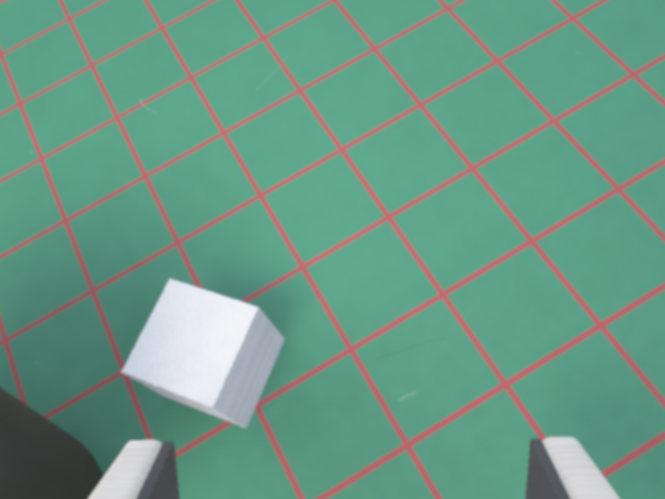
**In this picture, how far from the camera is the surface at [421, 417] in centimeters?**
18.2 cm

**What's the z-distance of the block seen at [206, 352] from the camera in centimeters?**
17.2 cm

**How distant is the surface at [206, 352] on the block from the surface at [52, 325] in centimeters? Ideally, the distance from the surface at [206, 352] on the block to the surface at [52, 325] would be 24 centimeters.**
7.5 cm

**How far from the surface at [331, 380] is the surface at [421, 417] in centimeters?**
2.8 cm

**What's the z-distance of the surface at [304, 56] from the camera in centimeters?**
24.8 cm

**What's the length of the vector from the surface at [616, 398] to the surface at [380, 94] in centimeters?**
12.7 cm

